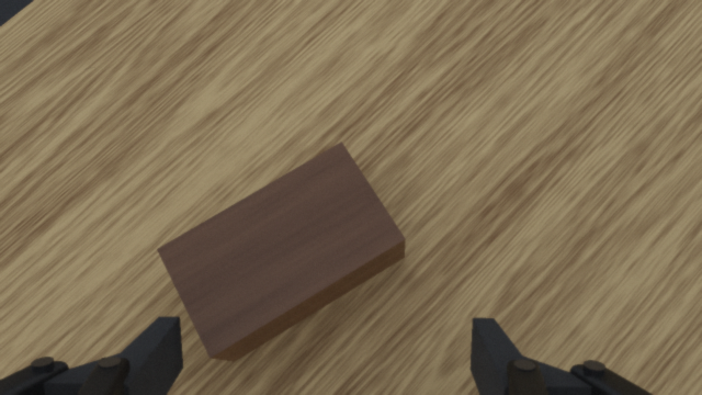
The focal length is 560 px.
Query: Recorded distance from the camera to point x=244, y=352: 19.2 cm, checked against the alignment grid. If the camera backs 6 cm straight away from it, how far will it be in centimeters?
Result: That would be 25.2 cm.
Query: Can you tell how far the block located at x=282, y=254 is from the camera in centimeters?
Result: Depth: 17.9 cm.
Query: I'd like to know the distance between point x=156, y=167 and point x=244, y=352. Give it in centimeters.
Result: Straight line: 8.2 cm.
